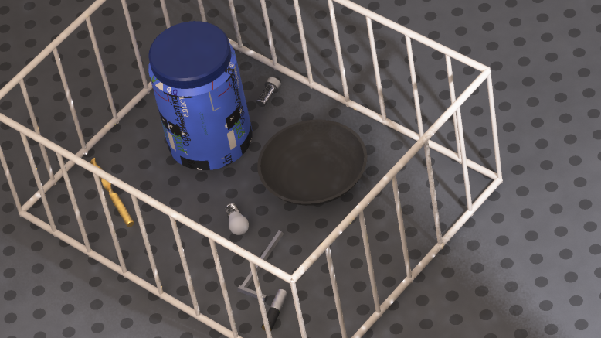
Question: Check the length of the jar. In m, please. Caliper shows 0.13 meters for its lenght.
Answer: 0.13

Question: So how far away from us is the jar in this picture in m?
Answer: 2.01

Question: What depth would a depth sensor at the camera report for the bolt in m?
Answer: 2.12

